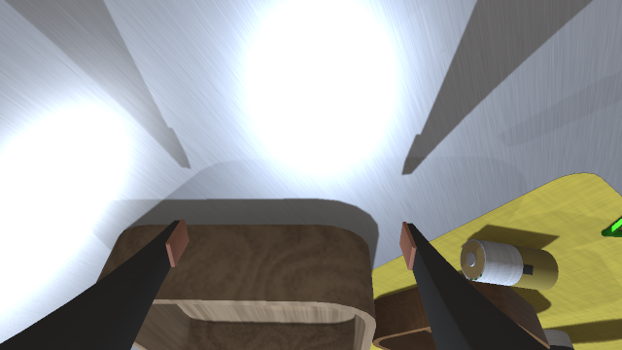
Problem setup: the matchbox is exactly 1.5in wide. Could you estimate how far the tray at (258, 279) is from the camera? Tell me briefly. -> Around 7.4in.
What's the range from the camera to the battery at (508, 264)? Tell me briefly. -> About 7.9in from the camera.
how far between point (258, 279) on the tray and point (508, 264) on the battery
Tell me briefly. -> That's roughly 5.9in.
